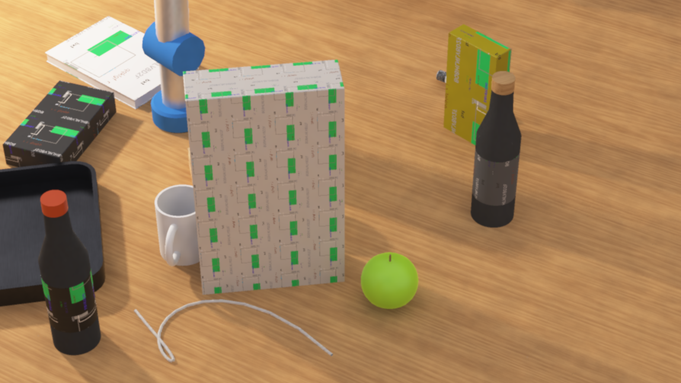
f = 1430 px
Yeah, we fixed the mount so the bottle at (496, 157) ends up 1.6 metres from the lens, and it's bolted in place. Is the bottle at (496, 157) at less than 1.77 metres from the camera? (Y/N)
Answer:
Y
